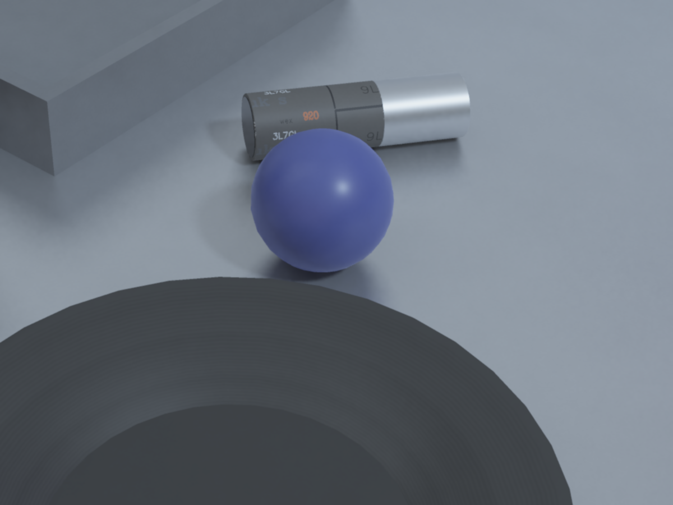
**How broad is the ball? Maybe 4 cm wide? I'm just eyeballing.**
approx. 3.9 cm

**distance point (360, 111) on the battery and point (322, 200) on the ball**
approx. 6.8 cm

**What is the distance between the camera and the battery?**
approx. 40.7 cm

